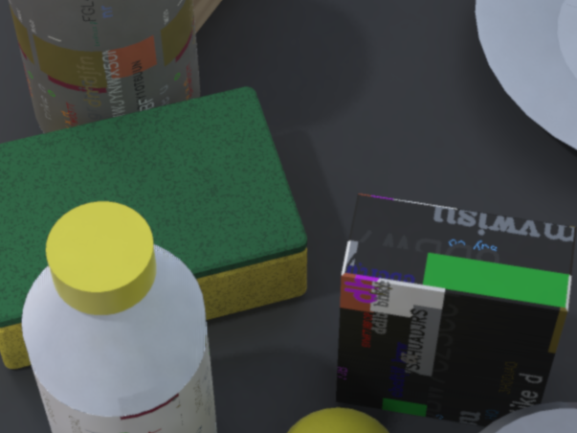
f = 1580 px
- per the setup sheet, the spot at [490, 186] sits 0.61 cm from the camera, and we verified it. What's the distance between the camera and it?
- That 0.61 cm doesn't fit this picture. I'd estimate 0.609 metres.
